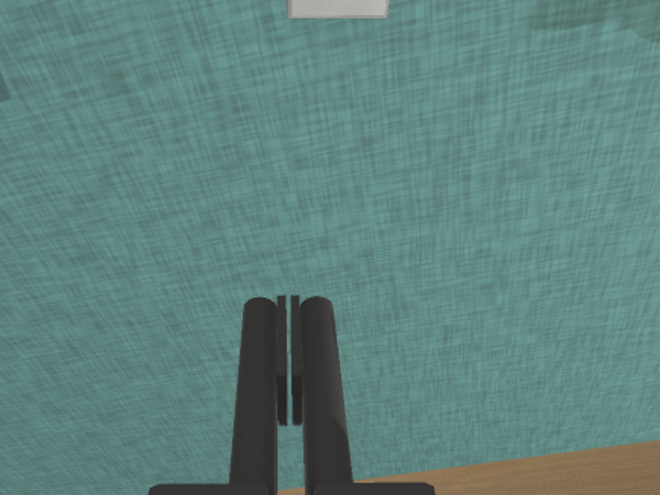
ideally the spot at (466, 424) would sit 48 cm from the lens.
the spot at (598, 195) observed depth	28.9 cm
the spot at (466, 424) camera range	44.2 cm
